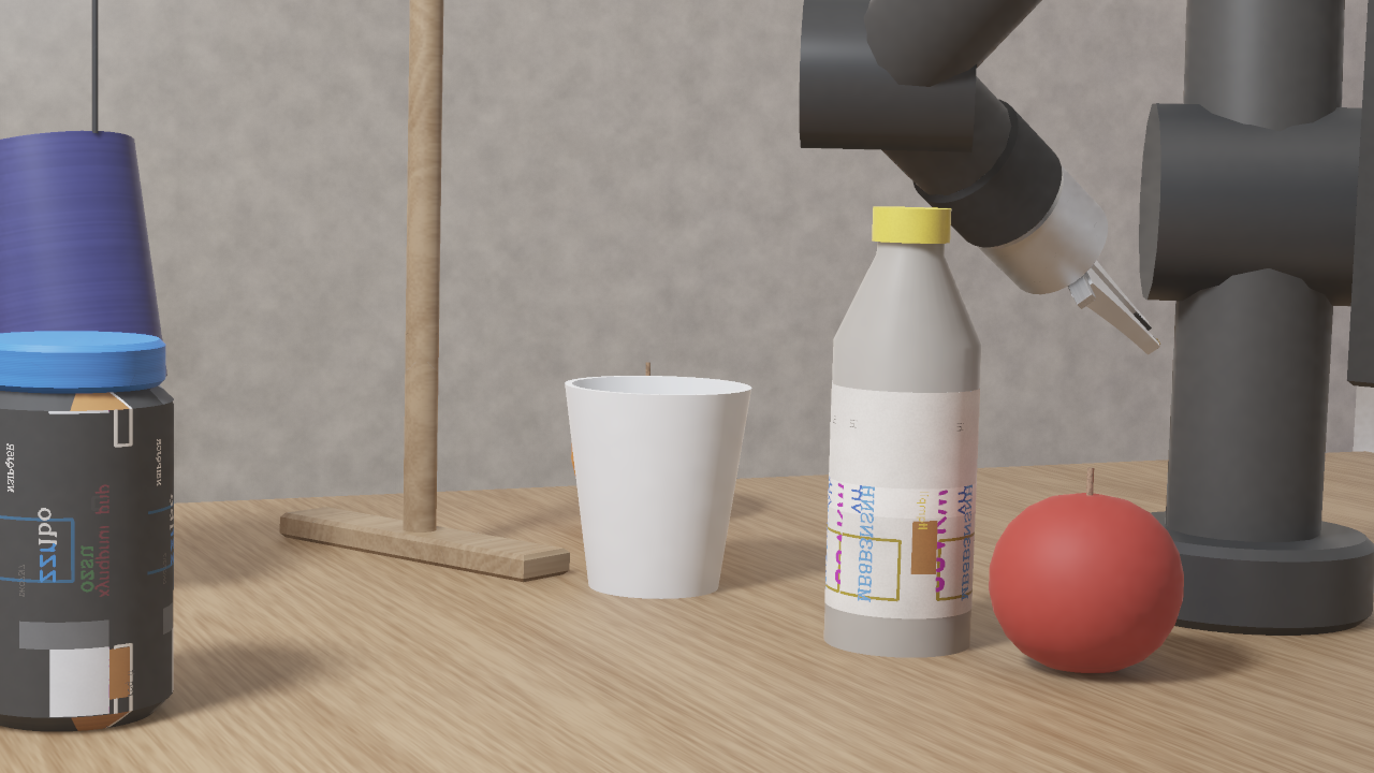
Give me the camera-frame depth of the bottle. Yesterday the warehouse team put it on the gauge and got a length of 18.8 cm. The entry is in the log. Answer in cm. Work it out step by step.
Physical size ≈ 18.8 cm (your figure)
Edges: (896, 656), (912, 207)
Apparent size = √((912 - 896)² + (656 - 207)²) = 449 px
Focal length ≈ 2260 px
Depth = focal length · physical size / apparent size = 2260 · 18.8 / 449 = 94.6 cm
